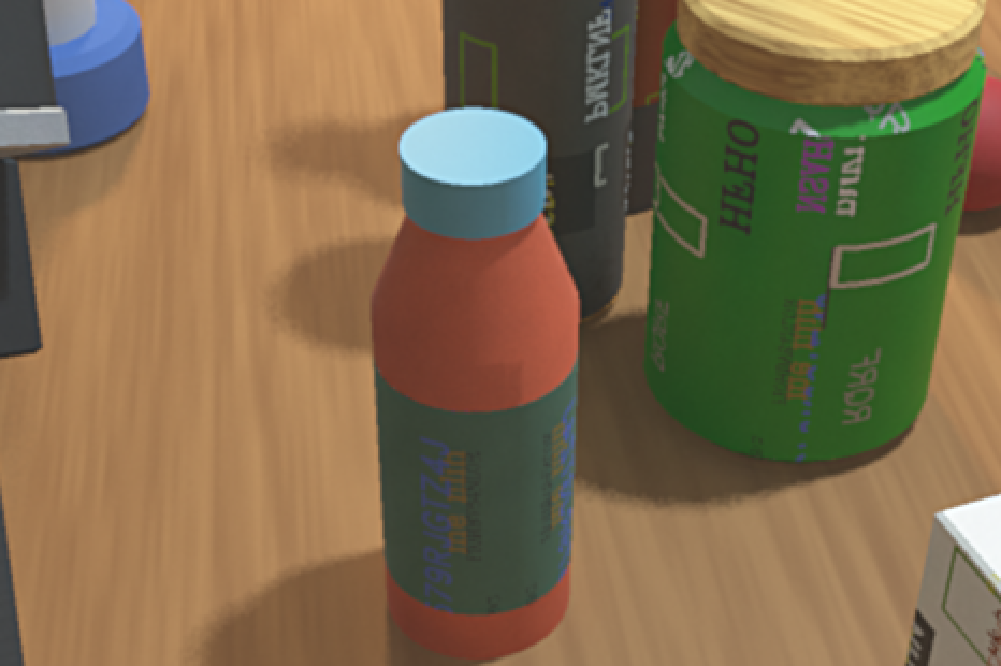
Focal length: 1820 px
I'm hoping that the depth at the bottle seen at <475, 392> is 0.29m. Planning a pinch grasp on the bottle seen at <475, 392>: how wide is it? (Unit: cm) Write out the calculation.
Depth ≈ 39.8 cm
Edge pixels: (374, 384), (576, 384)
Apparent span = 576 − 374 = 202 px
True span = depth × apparent span ÷ focal length = 39.8 × 202 ÷ 1820 = 4.4 cm
